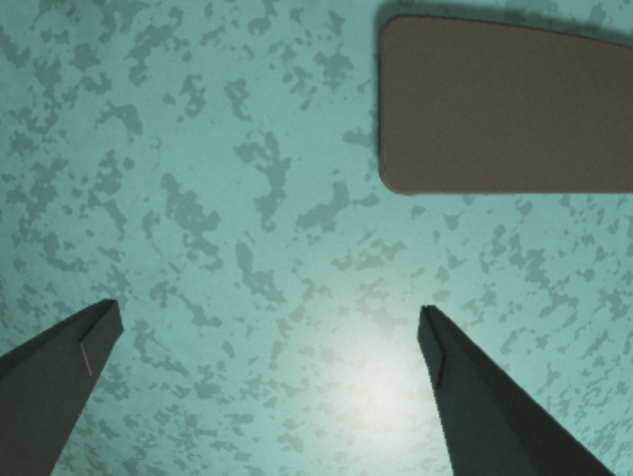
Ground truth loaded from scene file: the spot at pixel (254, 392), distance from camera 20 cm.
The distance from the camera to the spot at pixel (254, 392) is 20 cm.
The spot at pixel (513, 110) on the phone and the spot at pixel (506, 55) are 2 cm apart.
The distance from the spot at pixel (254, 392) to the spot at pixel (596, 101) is 21 cm.
